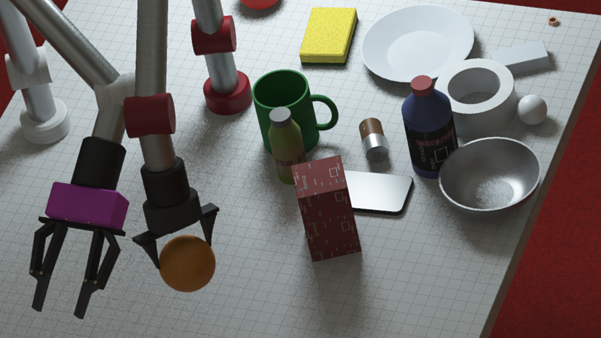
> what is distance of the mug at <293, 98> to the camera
around 4.49 meters
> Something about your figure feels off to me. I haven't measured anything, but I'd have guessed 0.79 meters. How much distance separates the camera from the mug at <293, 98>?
around 4.49 meters
